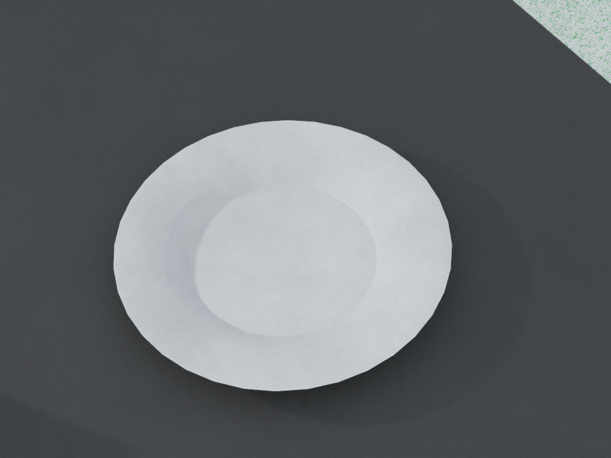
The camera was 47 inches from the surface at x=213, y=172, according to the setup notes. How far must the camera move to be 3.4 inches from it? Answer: 43.6 inches
